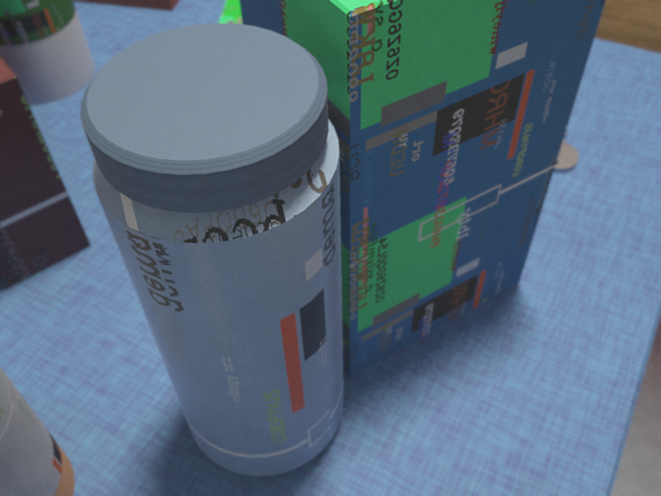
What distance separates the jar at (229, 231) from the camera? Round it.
~0.15 metres

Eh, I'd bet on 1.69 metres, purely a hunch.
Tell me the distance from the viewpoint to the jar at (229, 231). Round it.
~0.15 metres

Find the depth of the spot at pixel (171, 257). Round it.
~0.15 metres

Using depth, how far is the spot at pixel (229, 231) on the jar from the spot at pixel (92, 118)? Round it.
~0.04 metres

